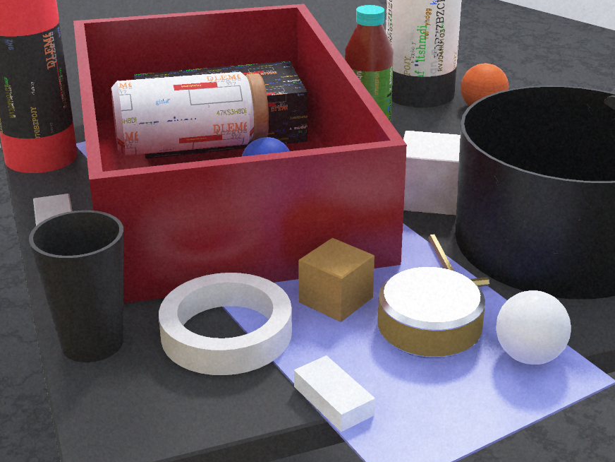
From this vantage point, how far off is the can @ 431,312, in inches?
around 30.1in
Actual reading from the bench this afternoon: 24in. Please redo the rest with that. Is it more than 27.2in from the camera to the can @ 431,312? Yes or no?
no
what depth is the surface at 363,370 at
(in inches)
around 23.9in
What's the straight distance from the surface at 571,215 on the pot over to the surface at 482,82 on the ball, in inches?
around 11.8in
